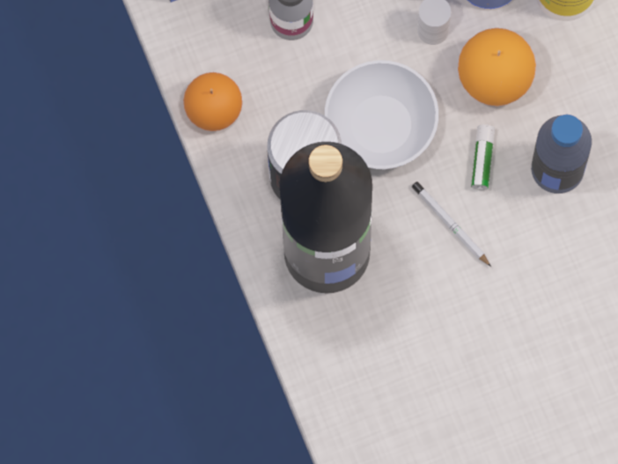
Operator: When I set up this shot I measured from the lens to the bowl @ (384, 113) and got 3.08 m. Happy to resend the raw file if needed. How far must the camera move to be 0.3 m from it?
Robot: 2.78 m.
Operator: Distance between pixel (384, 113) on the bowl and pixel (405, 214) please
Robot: 0.11 m.
